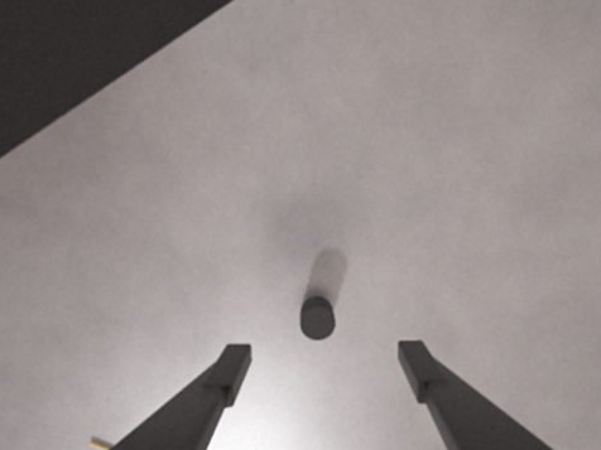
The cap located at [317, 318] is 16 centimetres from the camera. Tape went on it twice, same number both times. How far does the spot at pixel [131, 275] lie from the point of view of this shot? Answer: 17.6 centimetres.
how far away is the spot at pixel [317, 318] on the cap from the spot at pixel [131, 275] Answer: 9.7 centimetres.
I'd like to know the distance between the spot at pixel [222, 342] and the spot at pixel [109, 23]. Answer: 75.6 centimetres.
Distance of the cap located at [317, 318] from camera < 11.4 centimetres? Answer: No.
